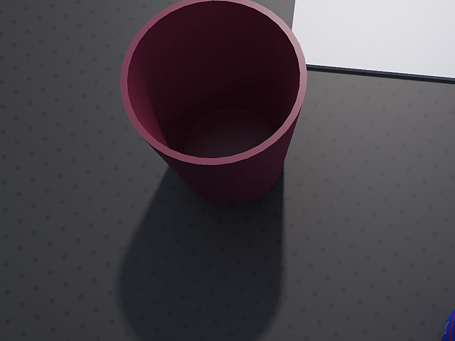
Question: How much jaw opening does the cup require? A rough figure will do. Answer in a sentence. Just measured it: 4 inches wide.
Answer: Width-wise, the cup comes in at 4 inches.

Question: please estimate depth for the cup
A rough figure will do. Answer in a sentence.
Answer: The depth of the cup is 21 inches.

